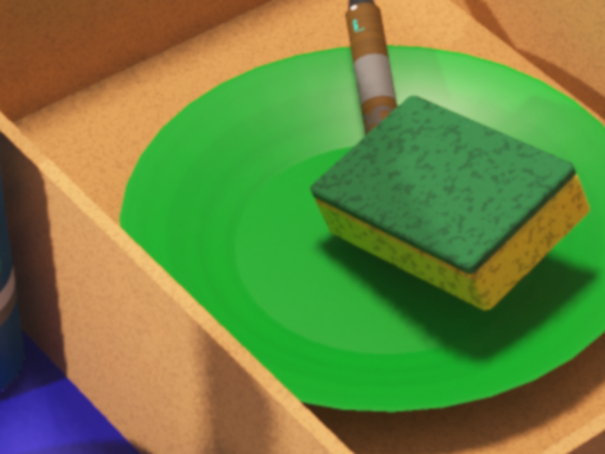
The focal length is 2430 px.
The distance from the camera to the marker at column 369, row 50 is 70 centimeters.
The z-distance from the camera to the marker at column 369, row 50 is 70 centimeters.
